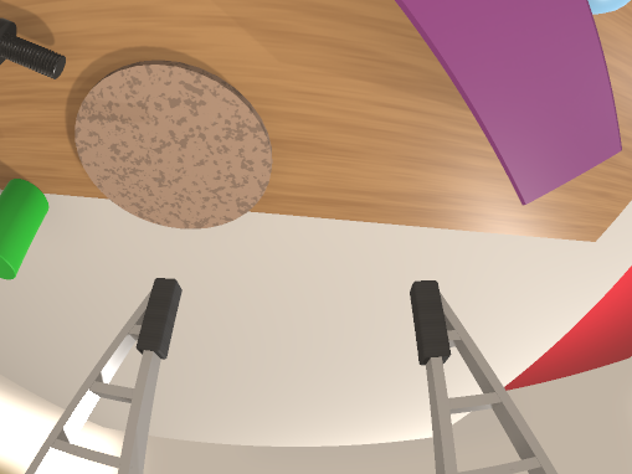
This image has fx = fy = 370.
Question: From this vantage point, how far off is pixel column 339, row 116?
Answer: 142 millimeters

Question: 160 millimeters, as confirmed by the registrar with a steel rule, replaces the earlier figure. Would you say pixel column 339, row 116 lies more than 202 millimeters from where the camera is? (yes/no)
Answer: no

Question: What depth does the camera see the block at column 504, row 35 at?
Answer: 71 millimeters

